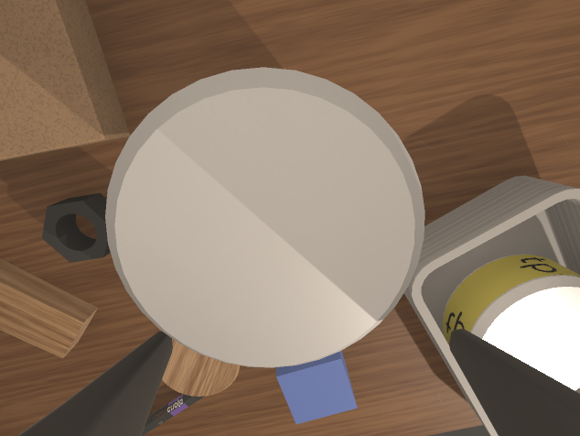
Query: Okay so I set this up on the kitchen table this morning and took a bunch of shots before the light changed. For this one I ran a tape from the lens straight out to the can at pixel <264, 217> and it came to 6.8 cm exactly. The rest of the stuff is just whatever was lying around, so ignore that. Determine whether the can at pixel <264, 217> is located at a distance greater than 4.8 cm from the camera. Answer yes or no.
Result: yes
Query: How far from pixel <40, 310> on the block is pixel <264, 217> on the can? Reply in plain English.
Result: The distance from pixel <264, 217> on the can to pixel <40, 310> on the block is 18.6 cm.
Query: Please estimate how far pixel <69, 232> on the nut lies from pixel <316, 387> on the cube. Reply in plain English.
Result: Straight-line distance, pixel <69, 232> on the nut to pixel <316, 387> on the cube: 16.3 cm.
